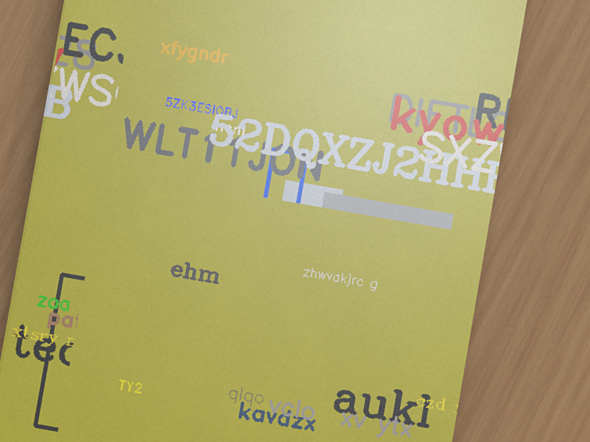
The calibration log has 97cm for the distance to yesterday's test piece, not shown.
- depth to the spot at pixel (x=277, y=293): 65.6cm
